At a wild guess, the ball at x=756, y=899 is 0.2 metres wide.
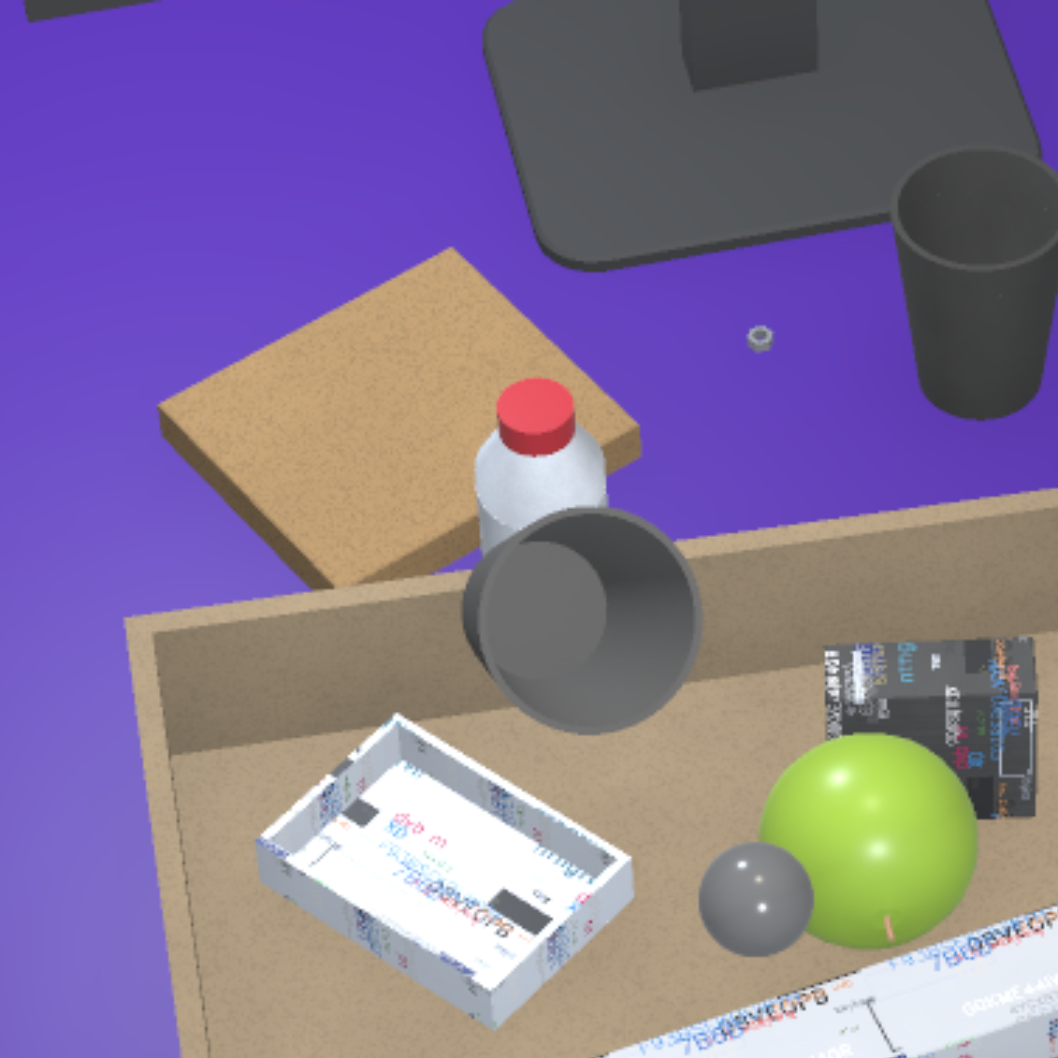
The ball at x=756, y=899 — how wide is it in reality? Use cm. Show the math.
Depth: about 220.6 cm
Opposite edges: (700, 899), (812, 899)
Span in pixels = 812 - 700 = 112 px
Focal length: about 6010 px
True span = depth * span in pixels / focal length = 220.6 * 112 / 6010 = 4.1 cm
